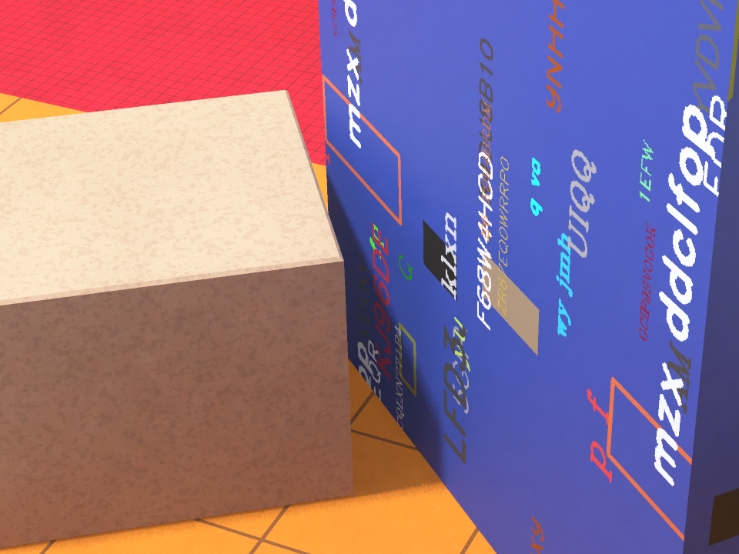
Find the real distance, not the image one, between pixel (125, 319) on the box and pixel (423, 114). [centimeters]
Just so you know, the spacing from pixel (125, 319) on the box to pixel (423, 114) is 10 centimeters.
10 centimeters

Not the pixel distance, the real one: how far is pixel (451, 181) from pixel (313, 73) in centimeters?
247.8 centimeters

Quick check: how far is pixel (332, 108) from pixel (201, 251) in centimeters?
7.8 centimeters

